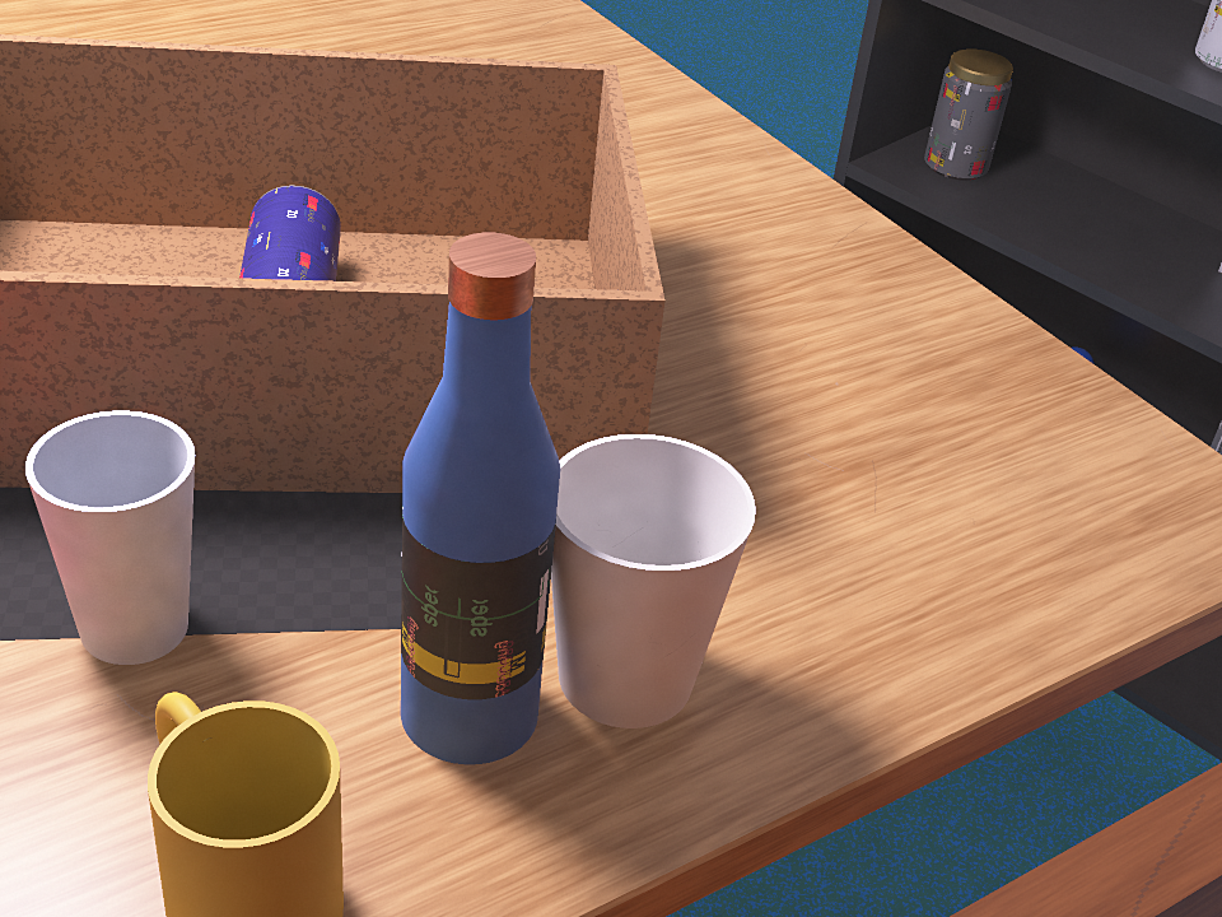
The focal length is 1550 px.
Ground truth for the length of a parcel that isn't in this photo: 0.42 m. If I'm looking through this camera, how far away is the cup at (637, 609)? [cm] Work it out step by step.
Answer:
Actual size: about 12.7 cm
Edges: (638, 727), (662, 437)
Apparent size = sqrt((662 - 638)^2 + (727 - 437)^2) = 291 px
Depth = focal length * actual size / apparent size = 1550 * 12.7 / 291 = 67.6 cm
